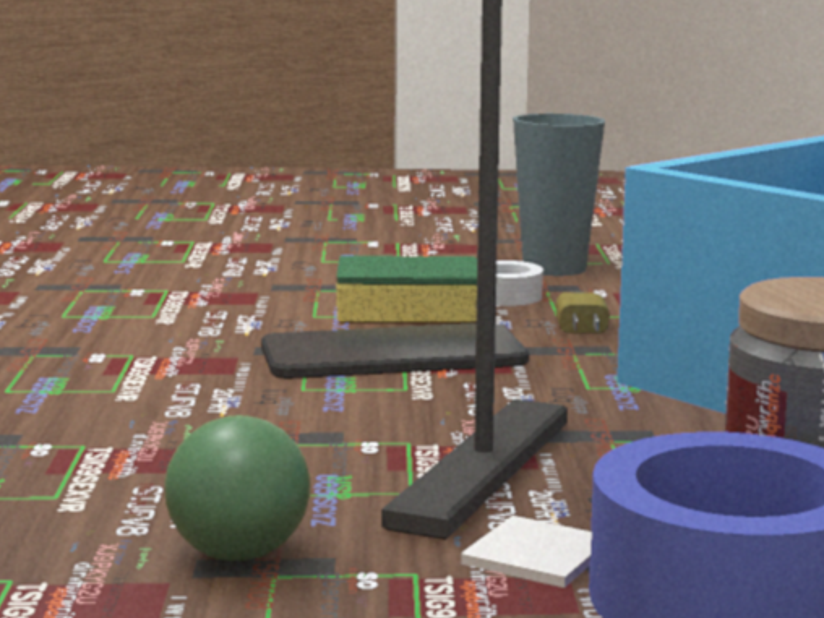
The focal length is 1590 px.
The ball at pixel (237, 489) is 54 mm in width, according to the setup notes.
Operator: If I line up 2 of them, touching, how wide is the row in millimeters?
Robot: 108 mm
